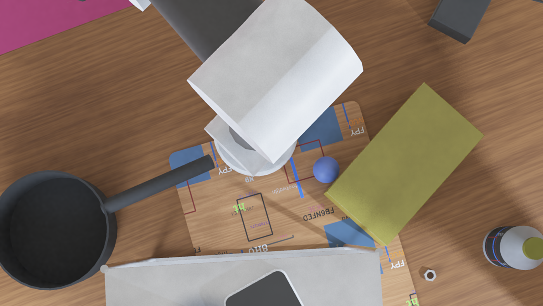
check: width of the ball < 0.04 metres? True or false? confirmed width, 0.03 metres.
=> true
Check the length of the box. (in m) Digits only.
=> 0.17
